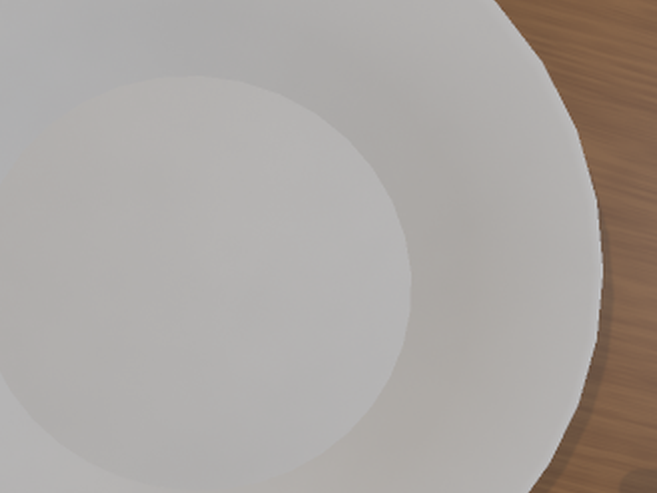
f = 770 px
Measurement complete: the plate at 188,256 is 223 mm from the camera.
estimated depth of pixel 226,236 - 223 mm
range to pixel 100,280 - 222 mm
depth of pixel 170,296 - 225 mm
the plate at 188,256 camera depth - 223 mm
